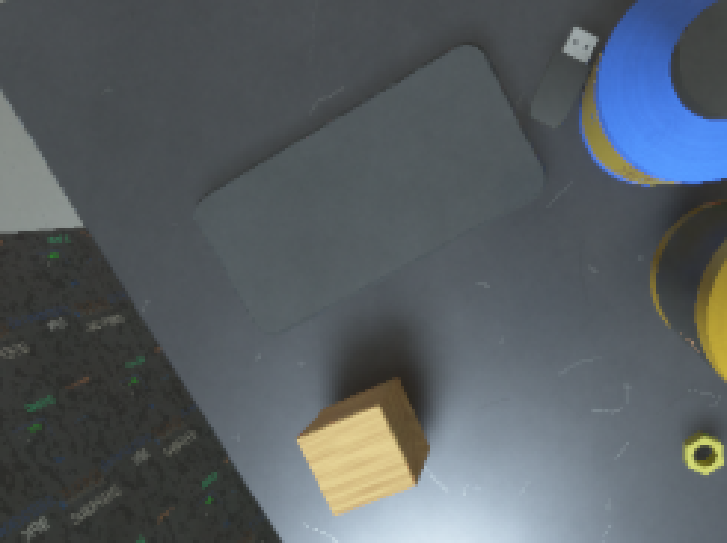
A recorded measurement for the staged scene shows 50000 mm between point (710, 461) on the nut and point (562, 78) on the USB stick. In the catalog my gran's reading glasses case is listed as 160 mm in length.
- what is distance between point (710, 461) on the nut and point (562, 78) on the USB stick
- Roughly 189 mm. The 50000 mm figure must have the wrong number or unit.
